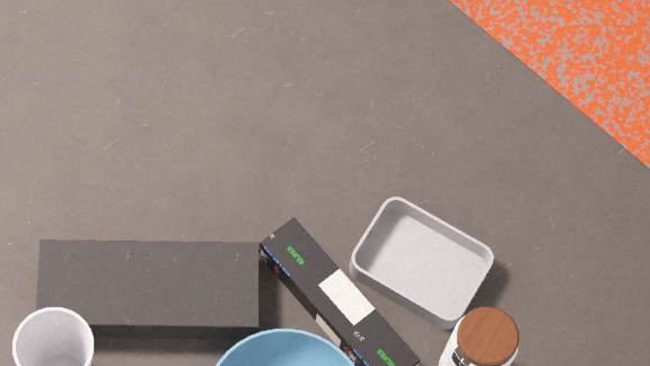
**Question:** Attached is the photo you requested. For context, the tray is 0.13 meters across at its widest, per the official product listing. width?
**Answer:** 0.13 meters

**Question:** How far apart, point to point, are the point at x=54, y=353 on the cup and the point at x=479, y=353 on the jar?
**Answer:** about 0.43 meters

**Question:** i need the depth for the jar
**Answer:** about 1.54 meters

